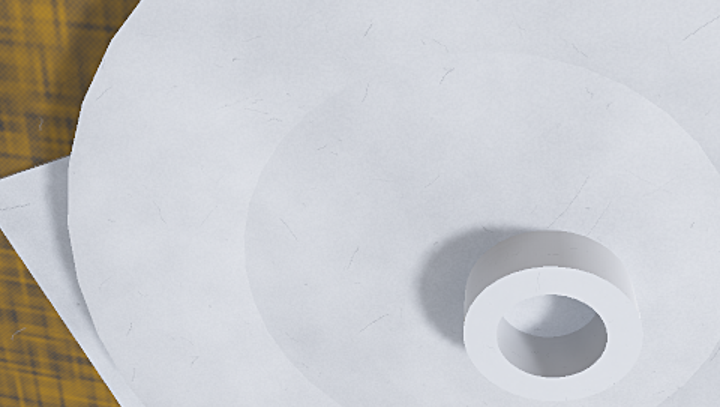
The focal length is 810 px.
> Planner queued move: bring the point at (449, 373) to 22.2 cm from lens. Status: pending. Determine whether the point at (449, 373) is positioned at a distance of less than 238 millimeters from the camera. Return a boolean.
false
